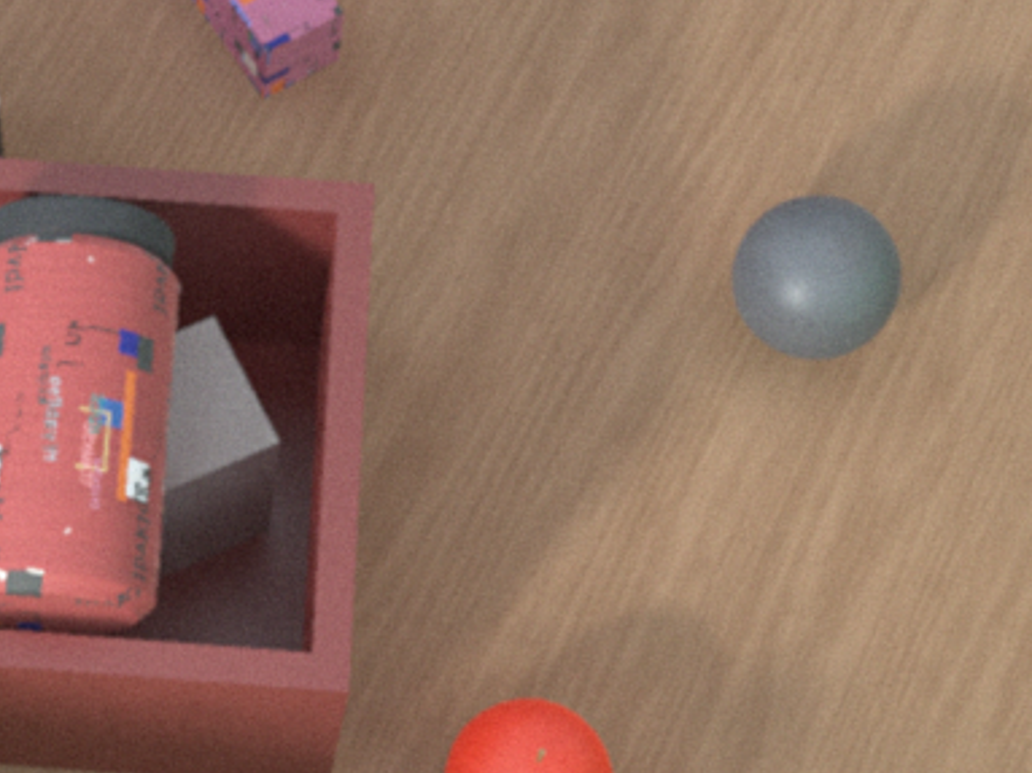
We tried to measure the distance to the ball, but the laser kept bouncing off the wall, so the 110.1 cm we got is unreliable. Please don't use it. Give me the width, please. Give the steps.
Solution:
Depth: about 109.6 cm
Opposite edges: (734, 277), (901, 277)
Apparent size = 901 - 734 = 167 px
Focal length: about 2770 px
True size = depth * apparent size / focal length = 109.6 * 167 / 2770 = 6.6 cm
